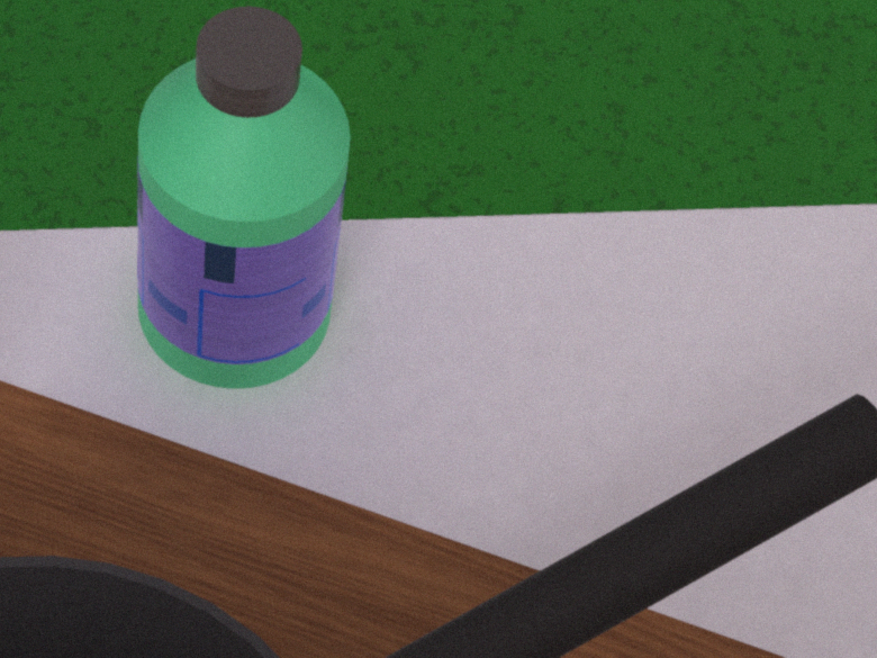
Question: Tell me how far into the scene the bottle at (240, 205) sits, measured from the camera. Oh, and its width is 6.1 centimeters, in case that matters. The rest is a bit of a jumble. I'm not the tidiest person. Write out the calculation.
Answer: True size = 6.1 cm (as stated)
Edges: (137, 195), (343, 200)
Apparent size = √((343 - 137)² + (200 - 195)²) = 206 px
Focal length ≈ 2710 px
Depth = focal length · true size / apparent size = 2710 · 6.1 / 206 = 80.2 cm
